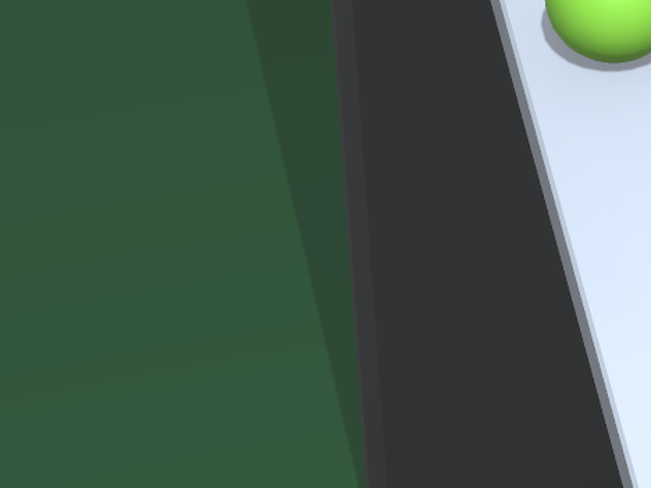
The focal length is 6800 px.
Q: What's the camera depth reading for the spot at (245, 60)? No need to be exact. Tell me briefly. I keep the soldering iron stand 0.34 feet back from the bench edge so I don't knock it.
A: Close to 16 feet.
